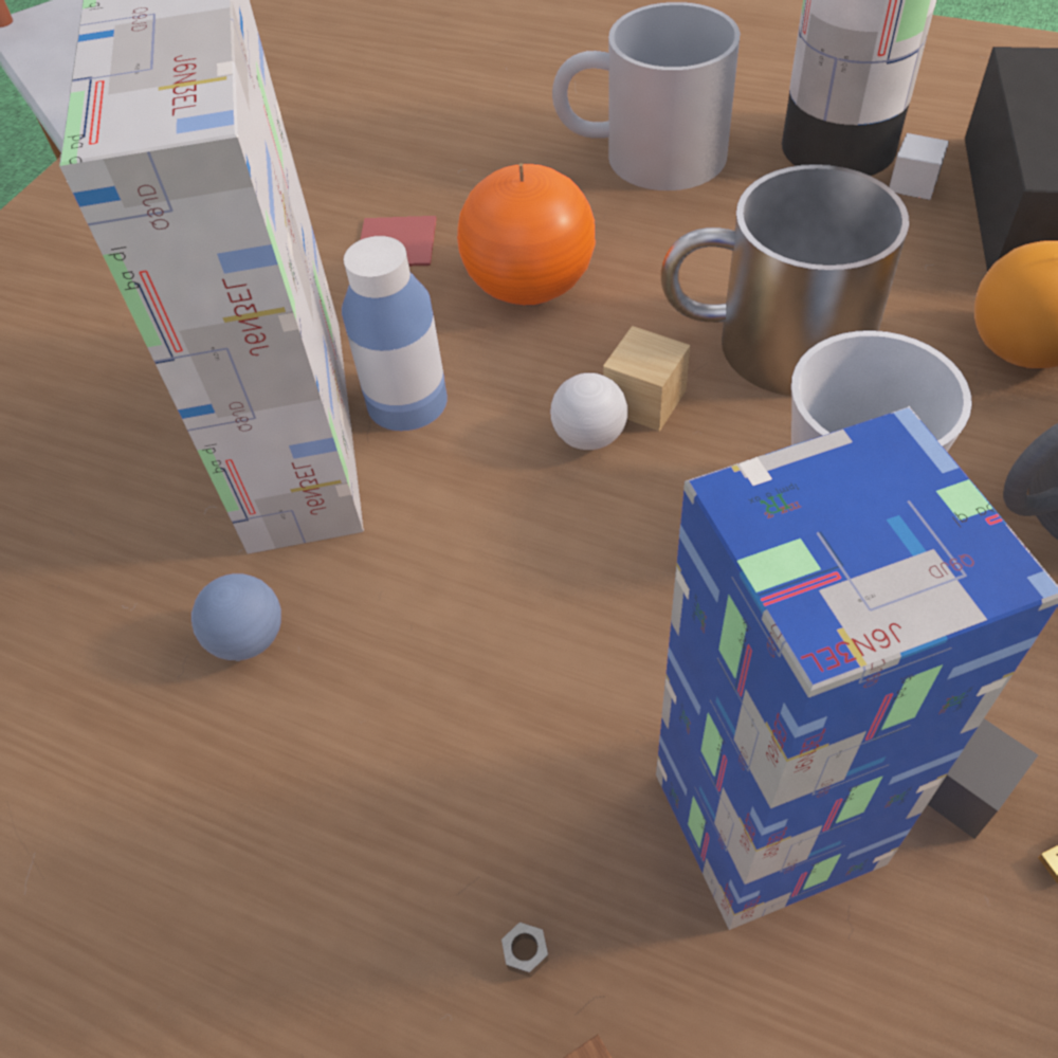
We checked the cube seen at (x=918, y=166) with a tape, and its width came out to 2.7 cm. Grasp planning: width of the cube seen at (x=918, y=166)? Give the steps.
Real span = 2.7 cm (from the question)
Answer: 2.7 cm
